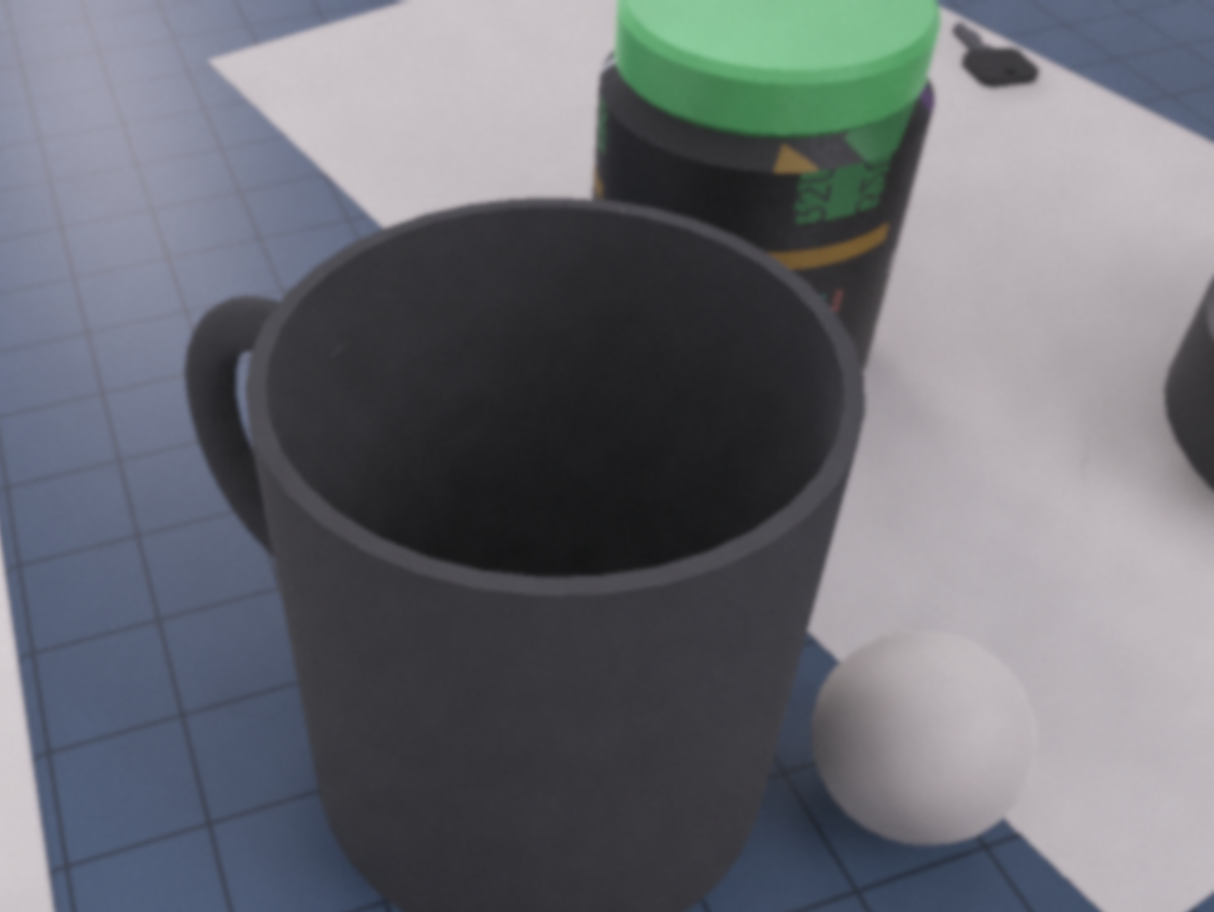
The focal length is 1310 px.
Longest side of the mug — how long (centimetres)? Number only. 13.2
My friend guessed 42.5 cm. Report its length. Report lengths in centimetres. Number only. 13.2
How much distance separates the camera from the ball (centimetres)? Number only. 22.6
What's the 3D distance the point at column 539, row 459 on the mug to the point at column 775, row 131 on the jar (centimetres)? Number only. 8.4
